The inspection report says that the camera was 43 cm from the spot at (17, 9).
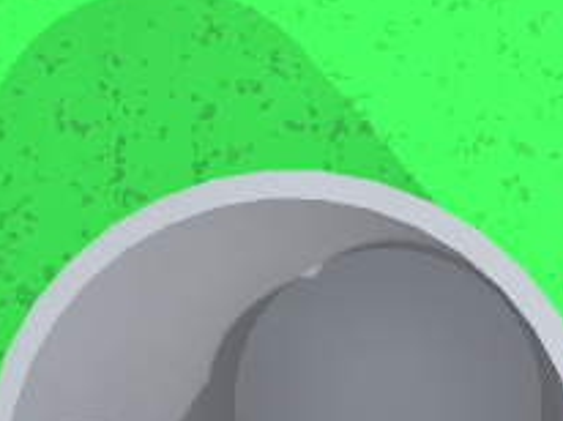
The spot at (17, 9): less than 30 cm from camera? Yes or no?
No

